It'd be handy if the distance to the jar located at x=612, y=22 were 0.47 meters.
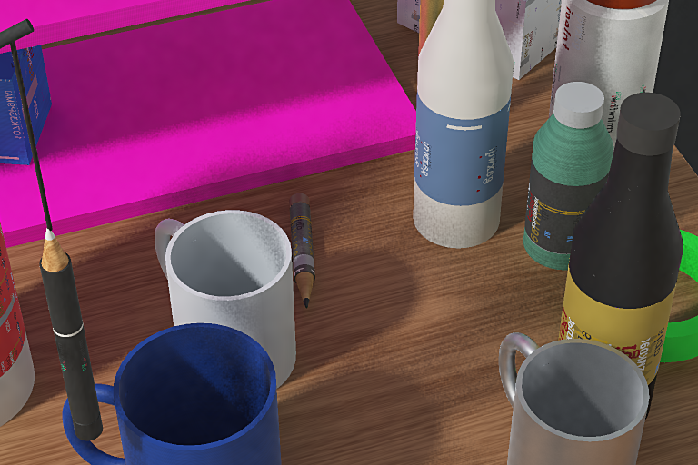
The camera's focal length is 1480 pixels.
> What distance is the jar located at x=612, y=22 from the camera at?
0.974 meters
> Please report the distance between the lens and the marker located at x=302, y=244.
0.993 meters
